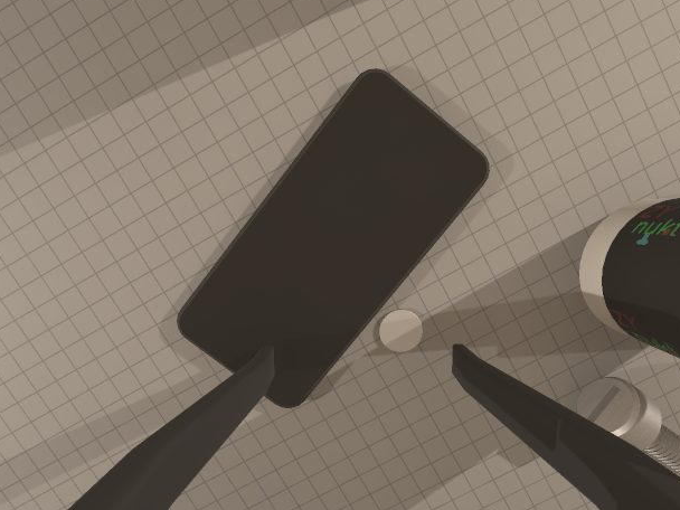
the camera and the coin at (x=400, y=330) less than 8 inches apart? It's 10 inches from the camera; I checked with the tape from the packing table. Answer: No
